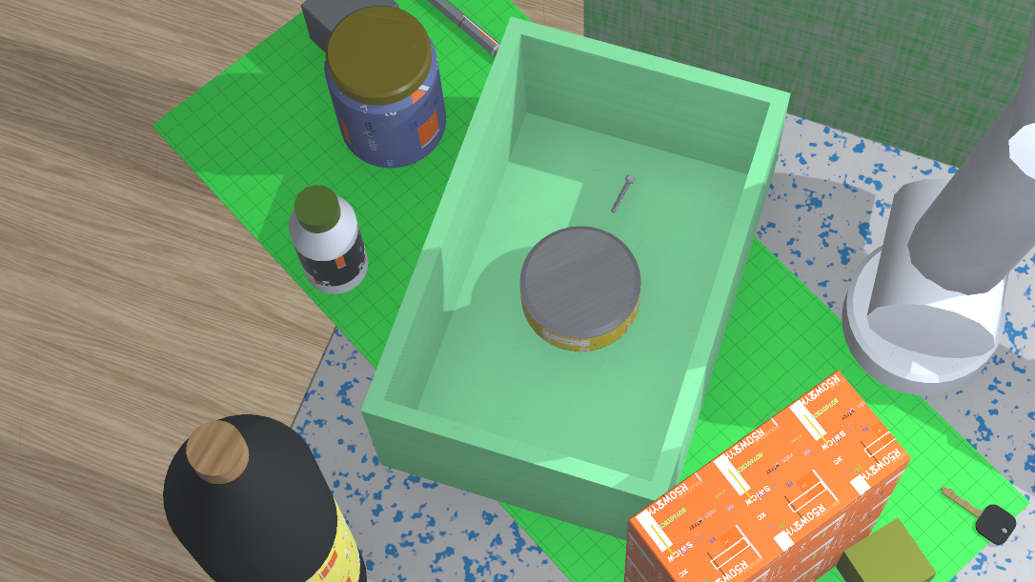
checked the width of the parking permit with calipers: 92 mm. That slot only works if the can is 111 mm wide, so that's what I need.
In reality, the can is 83 mm wide.
